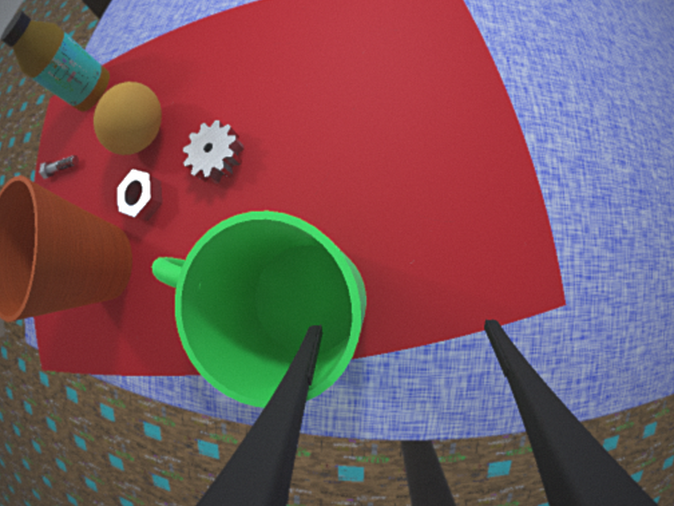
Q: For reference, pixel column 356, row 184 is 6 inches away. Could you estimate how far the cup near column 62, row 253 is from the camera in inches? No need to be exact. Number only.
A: 4
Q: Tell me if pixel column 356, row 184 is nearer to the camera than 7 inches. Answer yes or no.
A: yes
